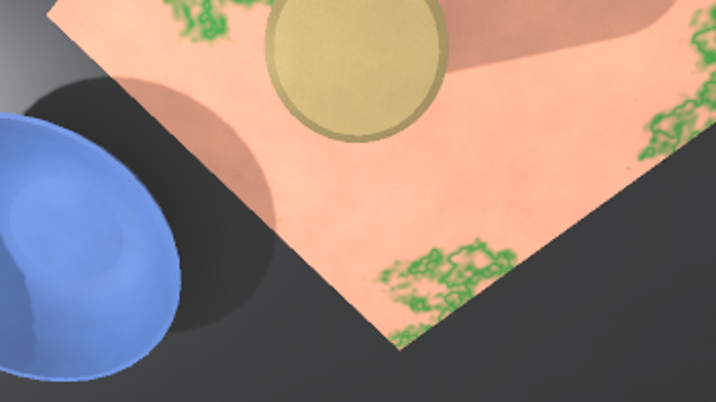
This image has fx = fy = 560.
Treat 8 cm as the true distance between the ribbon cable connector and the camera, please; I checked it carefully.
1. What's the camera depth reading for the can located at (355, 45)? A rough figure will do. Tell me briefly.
The depth is 20 cm.
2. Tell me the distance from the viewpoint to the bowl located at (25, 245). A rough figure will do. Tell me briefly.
Maybe 36 cm.
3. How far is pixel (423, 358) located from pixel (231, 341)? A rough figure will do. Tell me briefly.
Straight line: 14 cm.
